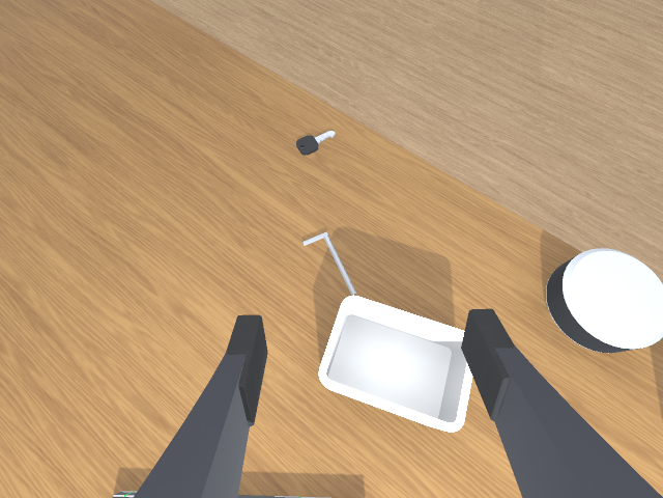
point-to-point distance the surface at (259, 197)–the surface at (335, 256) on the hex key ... 104mm.
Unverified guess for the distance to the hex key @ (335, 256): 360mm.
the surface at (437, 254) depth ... 348mm.
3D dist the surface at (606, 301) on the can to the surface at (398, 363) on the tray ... 175mm.
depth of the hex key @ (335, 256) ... 344mm.
